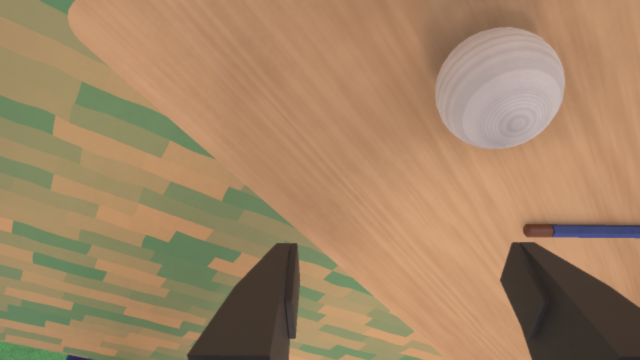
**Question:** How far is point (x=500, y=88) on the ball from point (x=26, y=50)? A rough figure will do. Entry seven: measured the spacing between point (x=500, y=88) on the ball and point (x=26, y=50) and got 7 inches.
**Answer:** 7 inches

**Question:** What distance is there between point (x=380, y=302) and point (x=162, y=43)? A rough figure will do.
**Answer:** 9 inches

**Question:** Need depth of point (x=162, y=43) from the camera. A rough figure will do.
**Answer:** 6 inches

